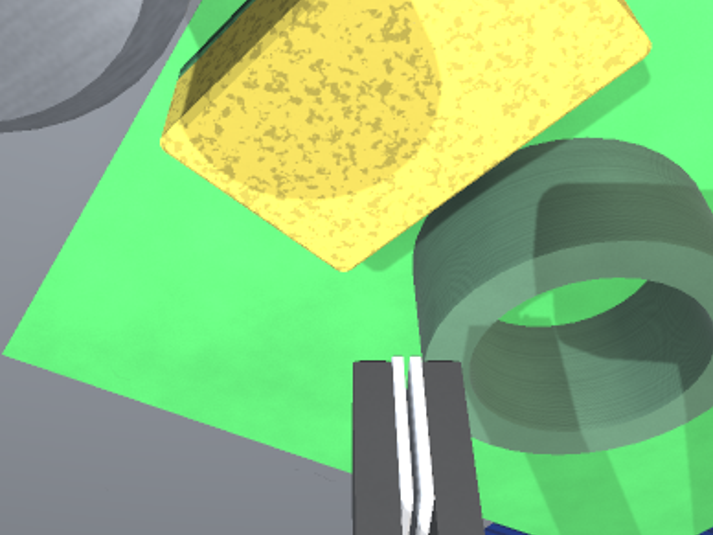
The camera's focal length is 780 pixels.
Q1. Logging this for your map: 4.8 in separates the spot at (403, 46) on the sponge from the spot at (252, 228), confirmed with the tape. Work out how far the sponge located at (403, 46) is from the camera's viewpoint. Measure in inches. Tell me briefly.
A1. 8 in from the camera.

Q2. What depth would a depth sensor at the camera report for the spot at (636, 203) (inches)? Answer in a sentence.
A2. That's 9.9 in.

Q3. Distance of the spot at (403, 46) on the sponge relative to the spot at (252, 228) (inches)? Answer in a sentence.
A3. It's 4.8 in, as stated.

